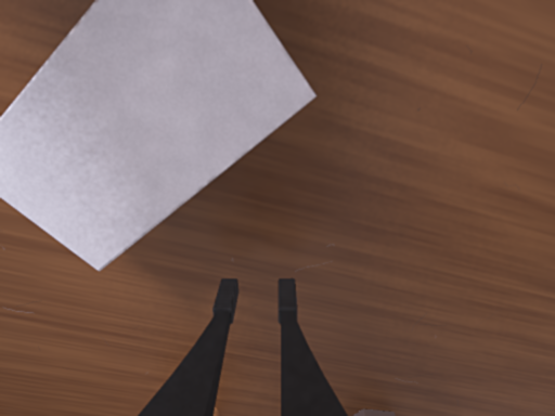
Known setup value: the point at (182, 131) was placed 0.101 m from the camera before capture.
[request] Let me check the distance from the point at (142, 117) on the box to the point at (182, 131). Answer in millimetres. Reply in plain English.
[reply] It comes to 15 millimetres.
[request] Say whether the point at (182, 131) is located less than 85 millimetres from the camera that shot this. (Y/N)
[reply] N
